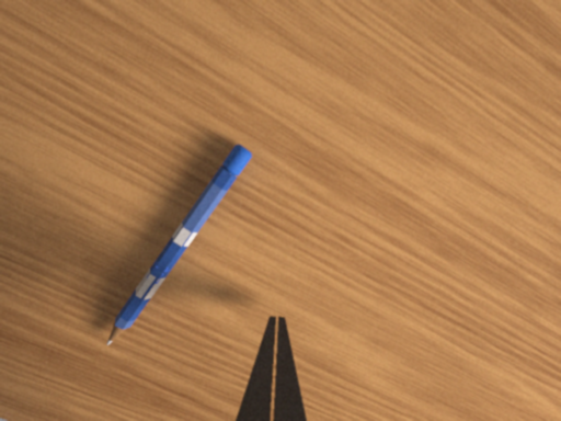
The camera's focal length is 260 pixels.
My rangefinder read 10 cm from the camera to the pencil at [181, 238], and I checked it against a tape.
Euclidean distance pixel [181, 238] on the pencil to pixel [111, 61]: 7 cm
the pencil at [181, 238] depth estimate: 10 cm
